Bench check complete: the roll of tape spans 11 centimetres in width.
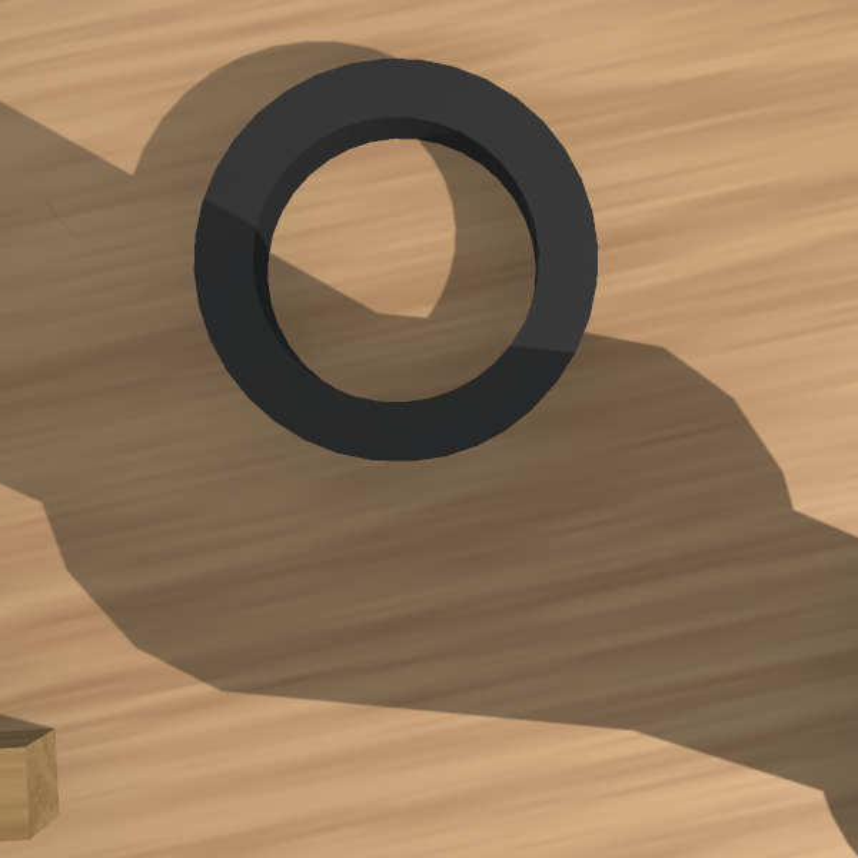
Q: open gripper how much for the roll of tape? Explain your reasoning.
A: Real span ≈ 11.0 cm (your figure)
There's nothing to calculate: the width is 11.0 cm.
